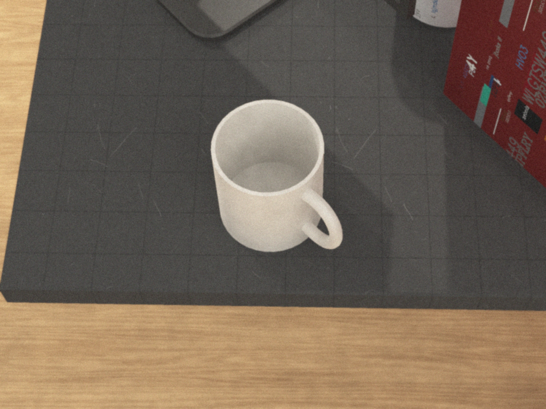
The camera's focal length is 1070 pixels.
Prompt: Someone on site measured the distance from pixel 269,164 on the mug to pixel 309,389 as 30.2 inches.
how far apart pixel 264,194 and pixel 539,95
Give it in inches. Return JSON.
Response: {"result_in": 10.5}

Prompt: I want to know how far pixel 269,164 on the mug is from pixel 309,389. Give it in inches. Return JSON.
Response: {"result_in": 30.2}

